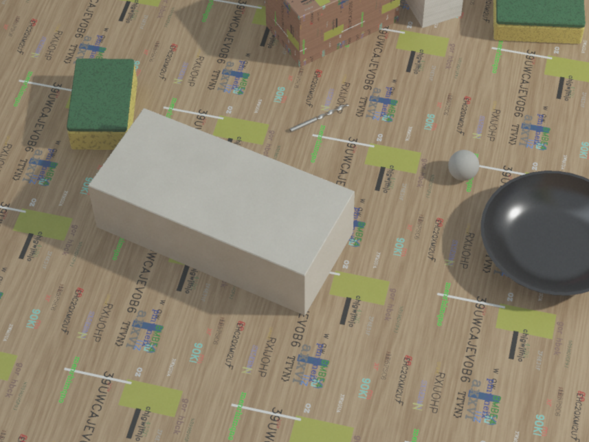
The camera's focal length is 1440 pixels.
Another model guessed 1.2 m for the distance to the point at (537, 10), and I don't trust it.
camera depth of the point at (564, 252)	1.4 m
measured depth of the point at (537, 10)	1.5 m
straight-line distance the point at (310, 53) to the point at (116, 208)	0.3 m
